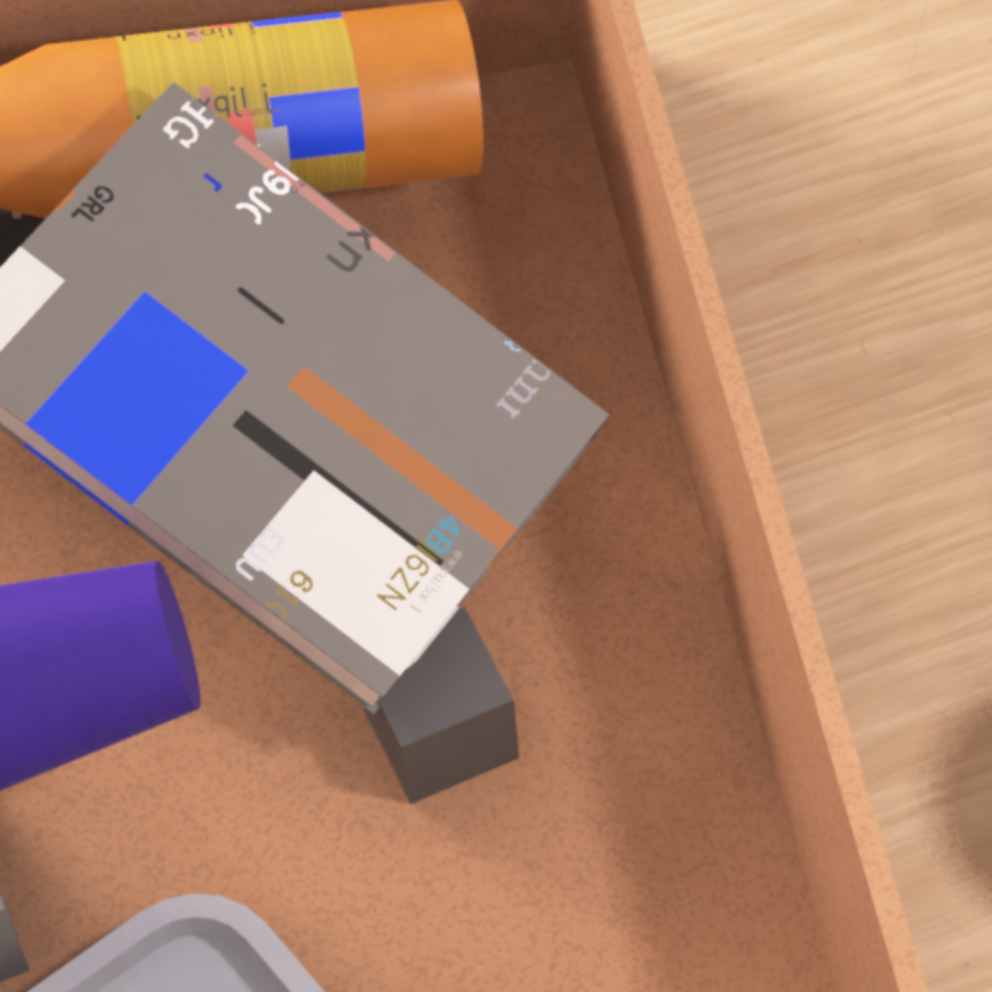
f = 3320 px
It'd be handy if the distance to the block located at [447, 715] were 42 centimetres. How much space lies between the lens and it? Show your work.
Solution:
Real span ≈ 4.3 cm
Edge pixels: (378, 739), (500, 677)
Span in the image = √((500 - 378)² + (739 - 677)²) = 137 px
Depth = focal length × real span / span in the image = 3320 × 4.3 / 137 = 104.2 cm
